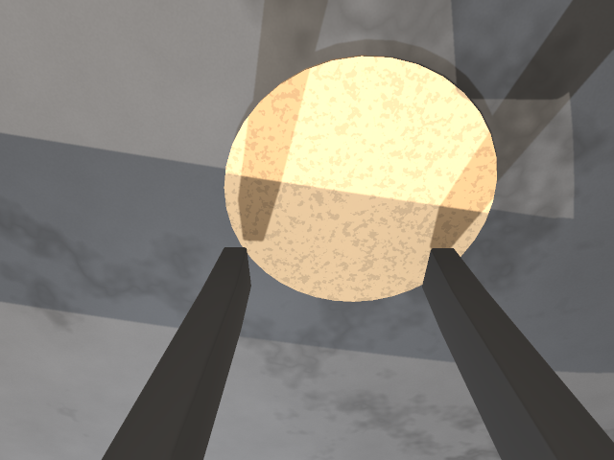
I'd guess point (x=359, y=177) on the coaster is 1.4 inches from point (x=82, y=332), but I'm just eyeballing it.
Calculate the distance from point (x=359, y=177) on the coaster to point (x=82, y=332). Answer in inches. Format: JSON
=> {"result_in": 6.5}
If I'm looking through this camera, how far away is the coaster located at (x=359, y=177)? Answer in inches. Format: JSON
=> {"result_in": 4.7}
